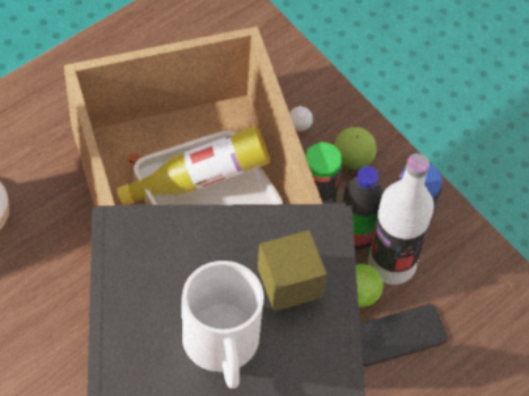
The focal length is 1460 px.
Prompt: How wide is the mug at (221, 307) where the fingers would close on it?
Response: about 0.07 m

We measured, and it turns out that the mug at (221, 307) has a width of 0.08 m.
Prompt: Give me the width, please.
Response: 0.08 m

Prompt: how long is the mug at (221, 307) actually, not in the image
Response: about 0.12 m

